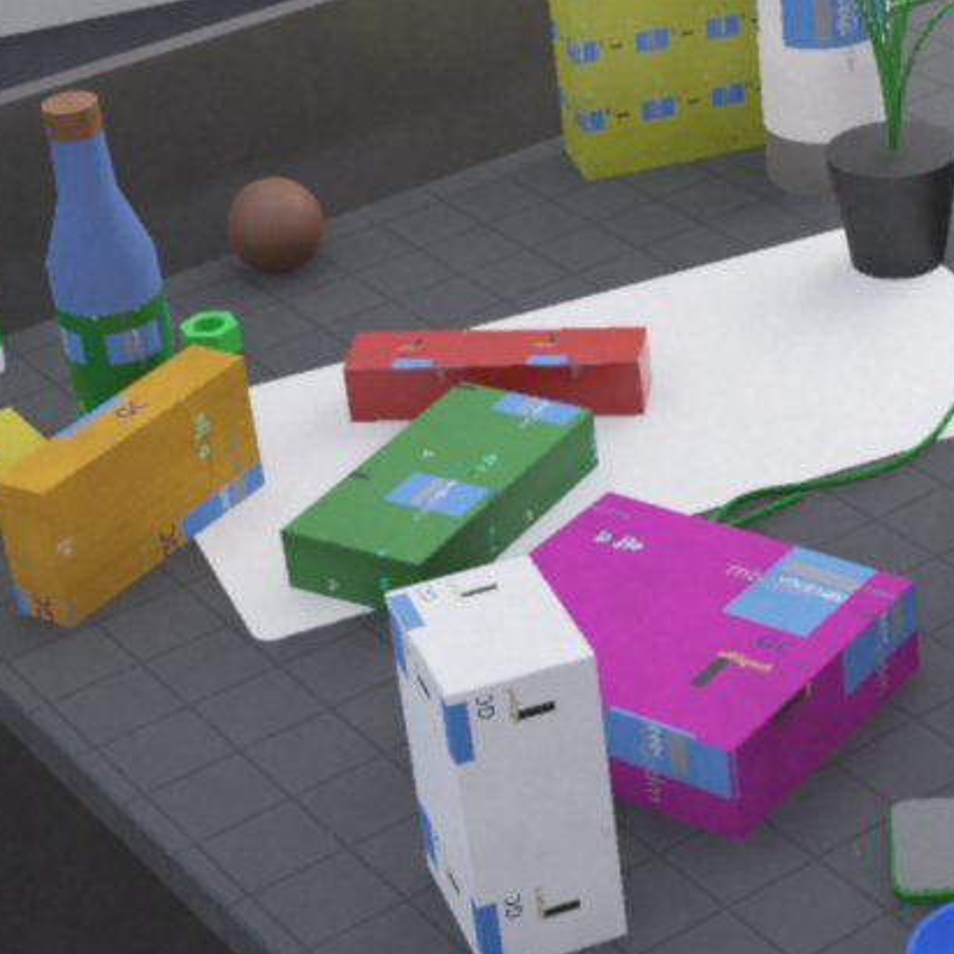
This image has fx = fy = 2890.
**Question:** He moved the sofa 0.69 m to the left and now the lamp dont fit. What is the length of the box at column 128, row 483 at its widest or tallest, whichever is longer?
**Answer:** 0.17 m

